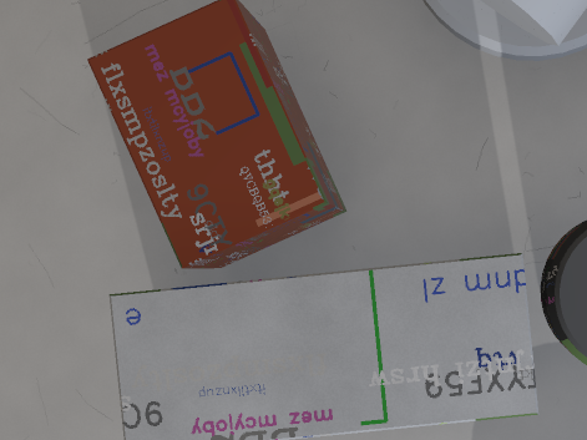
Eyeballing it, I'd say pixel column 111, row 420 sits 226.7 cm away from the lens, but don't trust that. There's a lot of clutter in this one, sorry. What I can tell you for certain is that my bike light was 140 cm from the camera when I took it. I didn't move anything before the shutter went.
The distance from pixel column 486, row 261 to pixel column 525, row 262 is 21.3 cm.
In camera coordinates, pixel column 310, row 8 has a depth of 119.5 cm.
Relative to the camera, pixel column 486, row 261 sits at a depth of 97.6 cm.
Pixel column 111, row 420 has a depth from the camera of 119.9 cm.
